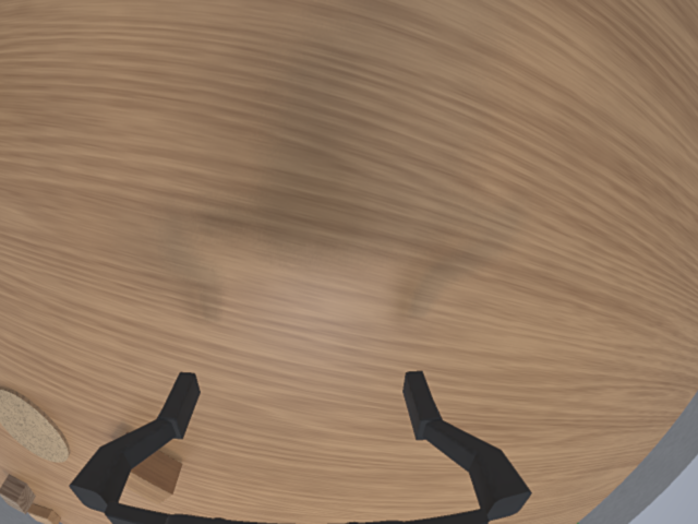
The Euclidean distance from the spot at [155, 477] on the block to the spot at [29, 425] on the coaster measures 13.7 centimetres.
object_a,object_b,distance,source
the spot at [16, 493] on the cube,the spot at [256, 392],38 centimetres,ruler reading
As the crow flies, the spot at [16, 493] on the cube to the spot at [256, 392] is 38 centimetres.
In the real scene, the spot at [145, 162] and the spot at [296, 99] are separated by 6.9 centimetres, point to point.
